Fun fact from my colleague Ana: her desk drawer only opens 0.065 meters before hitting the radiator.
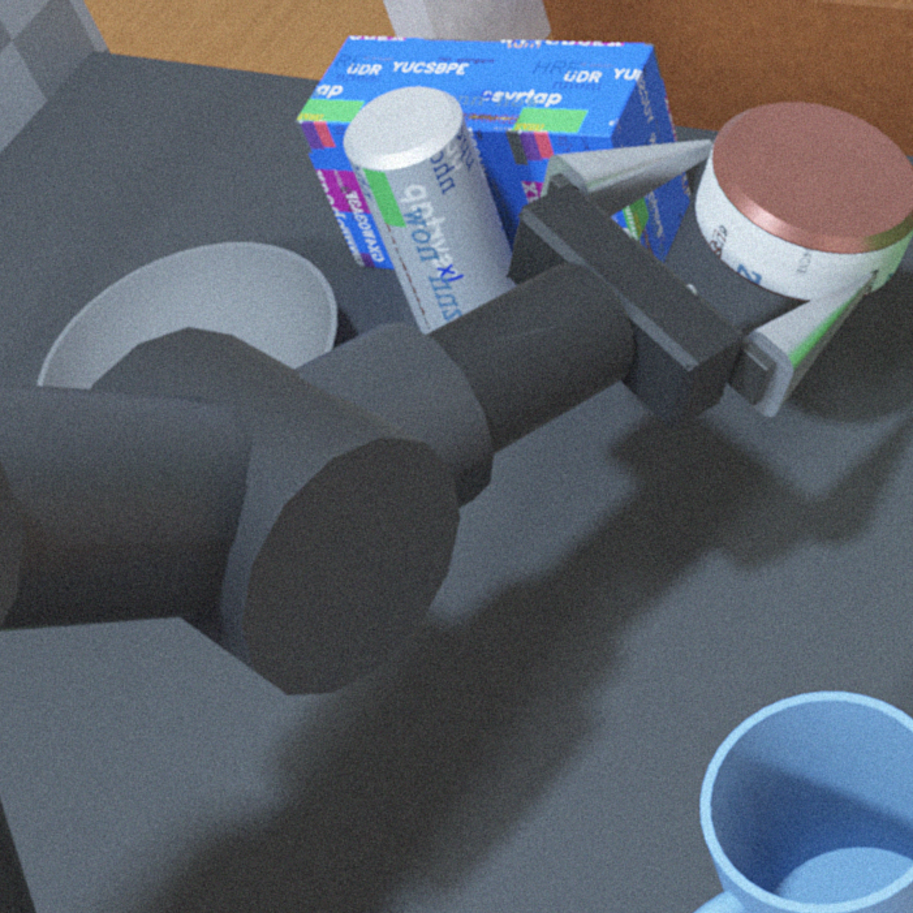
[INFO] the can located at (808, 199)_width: 0.082 meters
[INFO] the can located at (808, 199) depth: 0.679 meters
